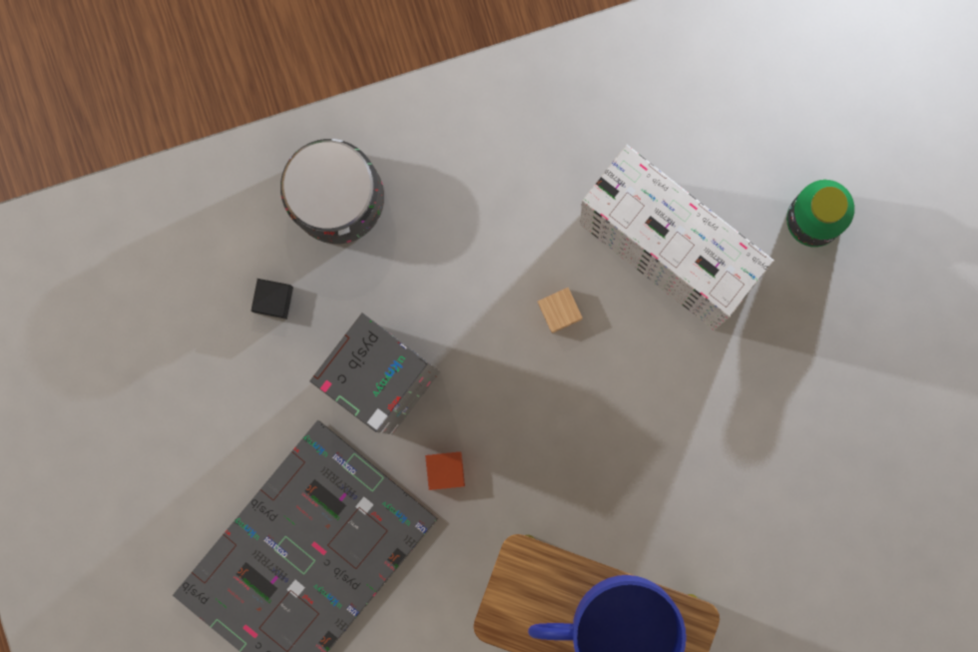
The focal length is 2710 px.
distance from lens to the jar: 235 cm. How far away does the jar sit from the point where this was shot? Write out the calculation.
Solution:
Depth ≈ 235.0 cm (given)
So the depth is 235.0 cm.
